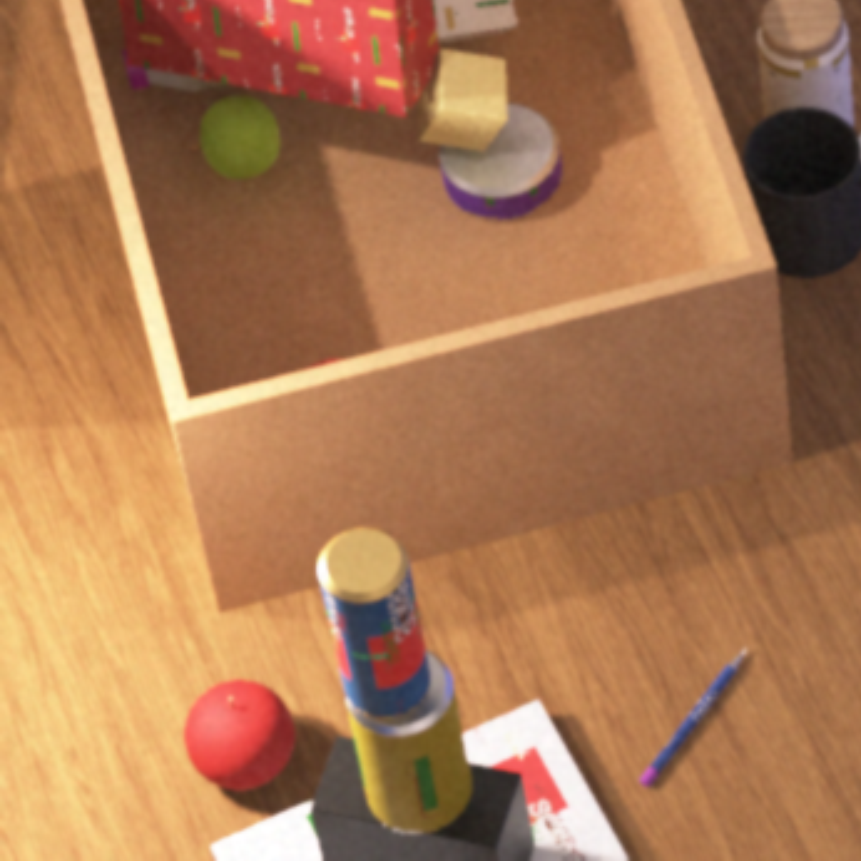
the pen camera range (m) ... 3.34
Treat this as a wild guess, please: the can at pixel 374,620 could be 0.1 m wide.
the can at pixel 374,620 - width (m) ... 0.05
